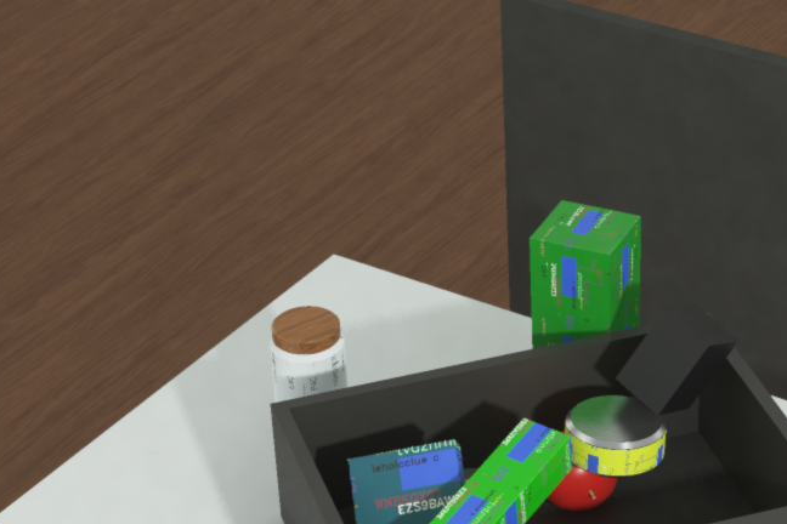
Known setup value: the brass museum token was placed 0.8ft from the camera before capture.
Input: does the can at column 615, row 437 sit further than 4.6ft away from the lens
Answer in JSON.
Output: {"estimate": true}
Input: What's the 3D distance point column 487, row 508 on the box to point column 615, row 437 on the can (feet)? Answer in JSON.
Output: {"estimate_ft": 0.5}
